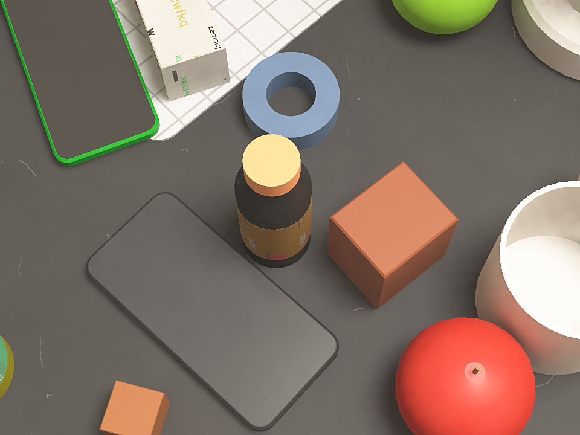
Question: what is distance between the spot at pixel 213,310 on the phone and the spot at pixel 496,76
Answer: 0.245 m

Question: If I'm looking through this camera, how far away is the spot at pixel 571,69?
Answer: 0.643 m

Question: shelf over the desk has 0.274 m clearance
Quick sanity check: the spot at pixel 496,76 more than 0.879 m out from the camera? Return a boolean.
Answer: False

